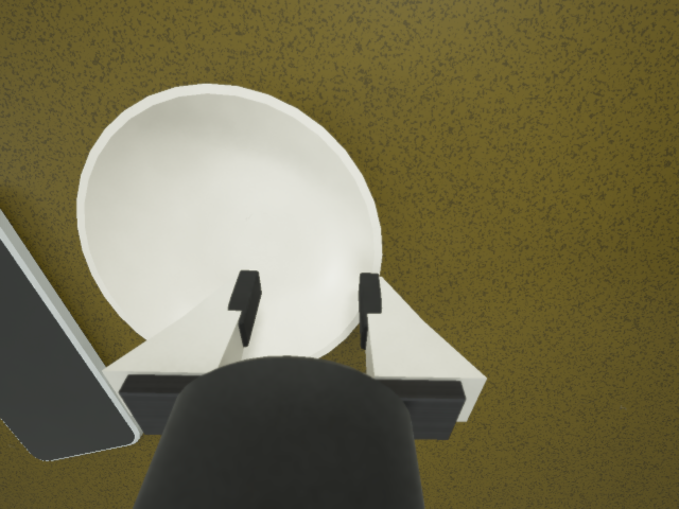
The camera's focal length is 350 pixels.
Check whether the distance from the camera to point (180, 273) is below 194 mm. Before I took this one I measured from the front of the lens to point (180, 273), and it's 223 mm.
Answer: no
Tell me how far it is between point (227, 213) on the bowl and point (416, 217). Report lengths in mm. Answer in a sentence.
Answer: I get 112 mm.
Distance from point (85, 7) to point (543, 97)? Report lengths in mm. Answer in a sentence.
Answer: I get 237 mm.
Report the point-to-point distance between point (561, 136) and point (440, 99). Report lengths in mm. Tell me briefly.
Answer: 68 mm
